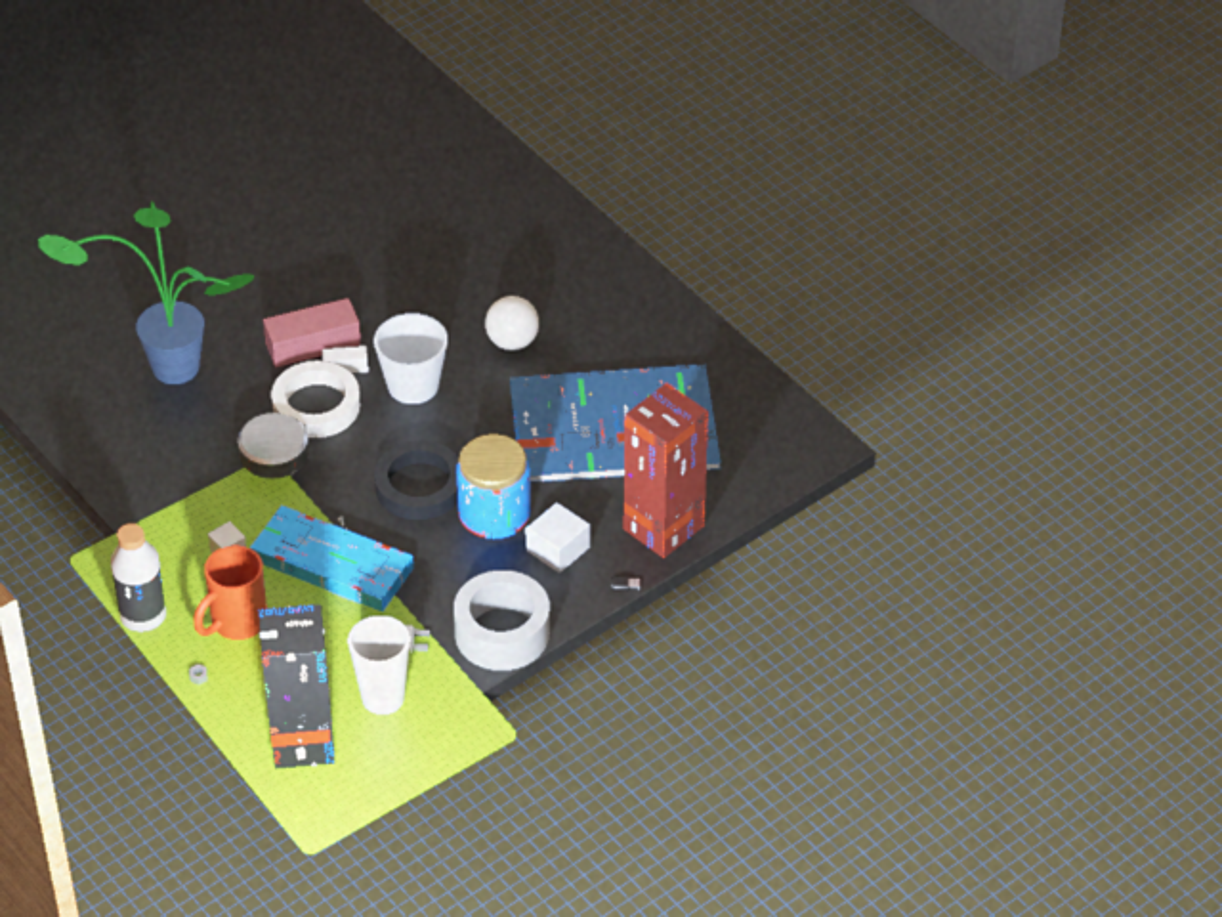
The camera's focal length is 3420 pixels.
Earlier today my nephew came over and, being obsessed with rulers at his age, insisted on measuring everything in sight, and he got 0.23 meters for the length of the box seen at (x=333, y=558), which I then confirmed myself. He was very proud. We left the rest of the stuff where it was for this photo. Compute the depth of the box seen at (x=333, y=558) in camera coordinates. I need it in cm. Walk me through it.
Physical span = 23.0 cm, as given
Endpoints: (263, 531), (400, 585)
Span in pixels = sqrt((400 - 263)^2 + (585 - 531)^2) = 147 px
Depth = focal length * physical span / span in pixels = 3420 * 23.0 / 147 = 535.1 cm
